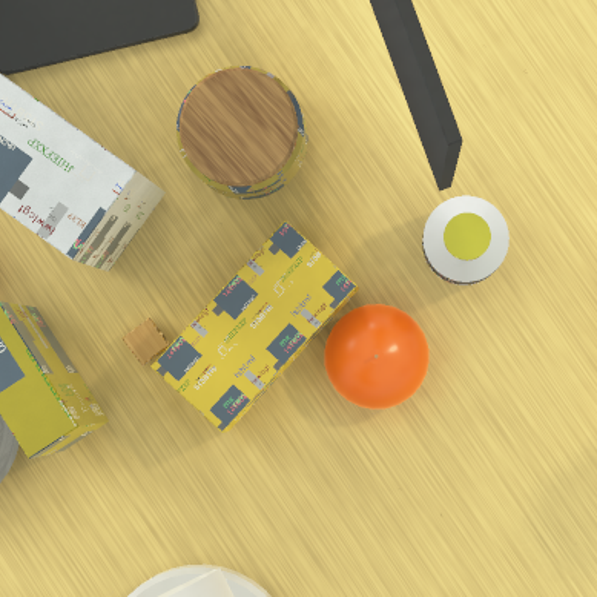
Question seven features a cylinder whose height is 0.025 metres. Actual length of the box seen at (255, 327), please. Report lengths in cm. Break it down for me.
Distance from the camera: about 183.3 cm
Opposite edges: (187, 401), (321, 255)
Apparent span = sqrt((321 - 187)^2 + (401 - 255)^2) = 198 px
Focal length: about 2840 px
Real span = distance from the camera * apparent span / focal length = 183.3 * 198 / 2840 = 12.8 cm
